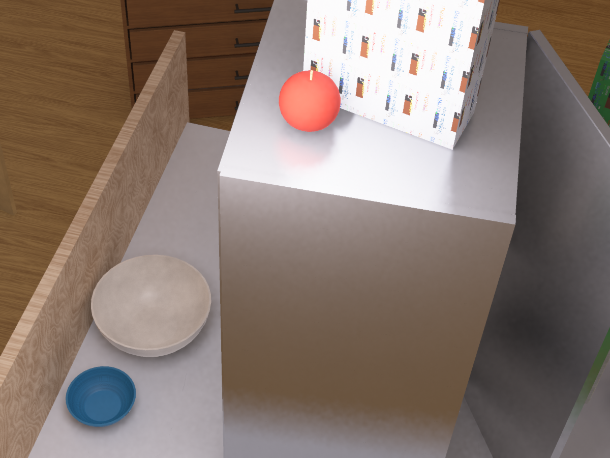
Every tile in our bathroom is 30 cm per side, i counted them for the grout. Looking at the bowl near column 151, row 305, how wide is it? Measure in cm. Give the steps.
Distance ~ 161.5 cm
Endpoints: (99, 331), (204, 278)
Span in pixels = sqrt((204 - 99)**2 + (331 - 278)**2) = 118 px
Focal length ~ 1050 px
True span = distance * span in pixels / focal length = 161.5 * 118 / 1050 = 18.1 cm
